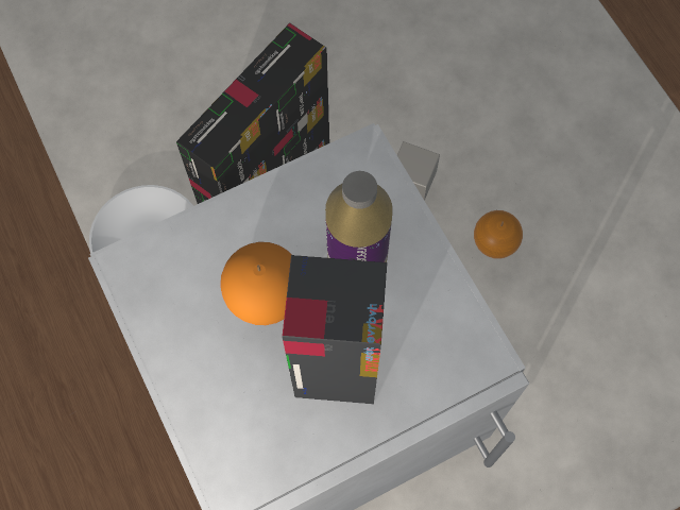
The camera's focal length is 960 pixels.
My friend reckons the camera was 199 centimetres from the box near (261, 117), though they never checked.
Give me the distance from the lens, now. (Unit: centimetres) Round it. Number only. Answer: 100
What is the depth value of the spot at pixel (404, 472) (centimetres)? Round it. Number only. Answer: 105
